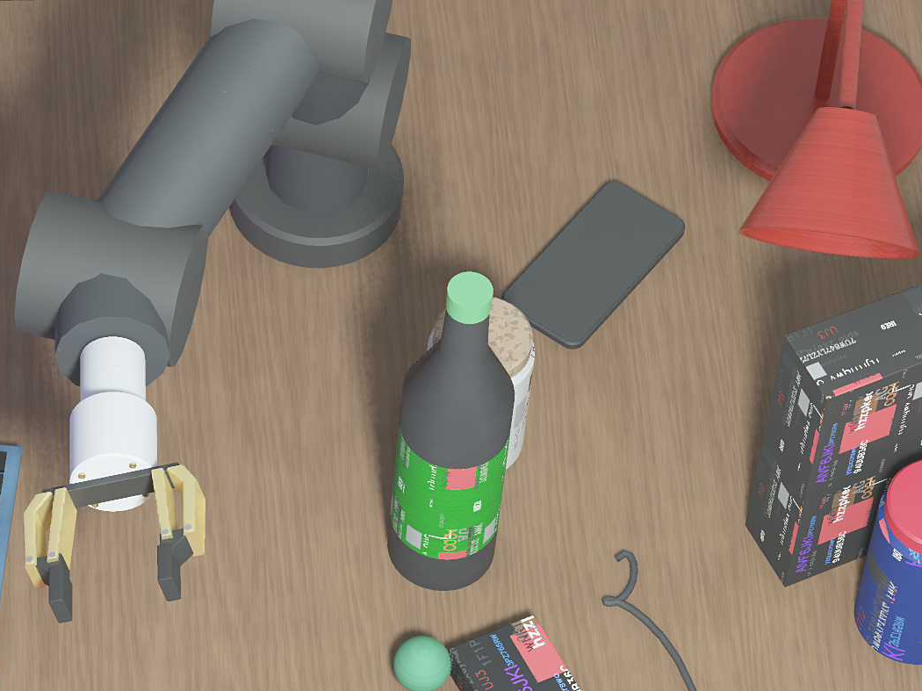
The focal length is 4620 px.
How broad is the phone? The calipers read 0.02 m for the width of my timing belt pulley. Approx. 0.07 m
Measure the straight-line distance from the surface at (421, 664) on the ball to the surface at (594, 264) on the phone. Approx. 0.39 m
